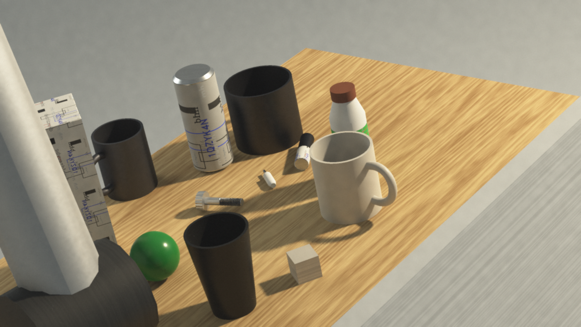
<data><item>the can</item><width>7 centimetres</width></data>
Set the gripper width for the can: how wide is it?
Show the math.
True size ≈ 7.0 cm (given)
So the width is 7.0 cm.
